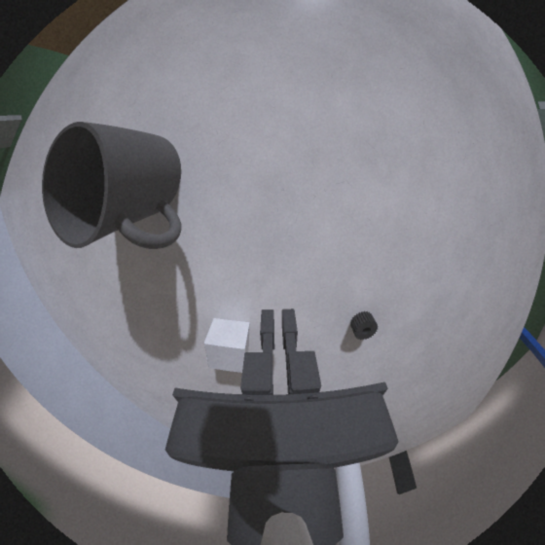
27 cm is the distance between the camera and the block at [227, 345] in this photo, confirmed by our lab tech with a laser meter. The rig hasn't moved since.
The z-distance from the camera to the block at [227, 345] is 27 cm.
